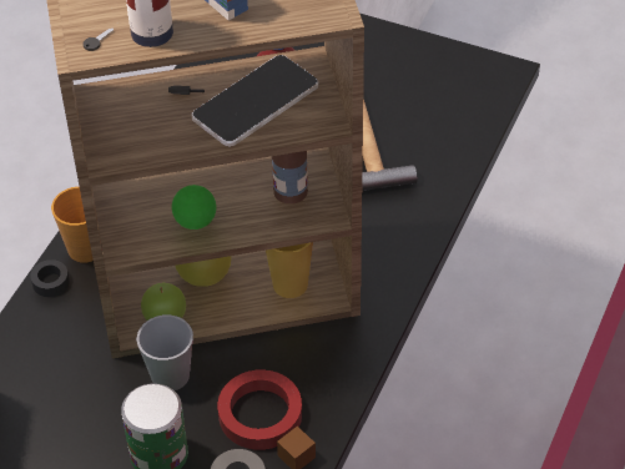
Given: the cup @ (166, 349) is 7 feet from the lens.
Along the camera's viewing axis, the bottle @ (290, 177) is 7 feet out.
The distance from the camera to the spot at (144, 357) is 7 feet.
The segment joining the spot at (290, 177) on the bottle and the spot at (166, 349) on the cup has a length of 1 foot.
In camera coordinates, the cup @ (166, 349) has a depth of 7 feet.
